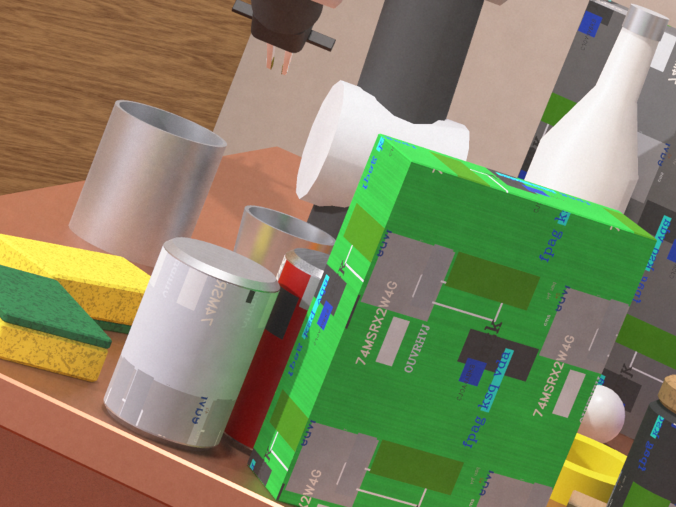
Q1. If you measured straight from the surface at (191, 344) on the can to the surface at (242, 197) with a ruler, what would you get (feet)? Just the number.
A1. 3

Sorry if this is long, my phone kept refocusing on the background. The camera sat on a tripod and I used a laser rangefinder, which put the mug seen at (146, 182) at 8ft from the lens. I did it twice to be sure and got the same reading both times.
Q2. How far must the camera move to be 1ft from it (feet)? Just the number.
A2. 7

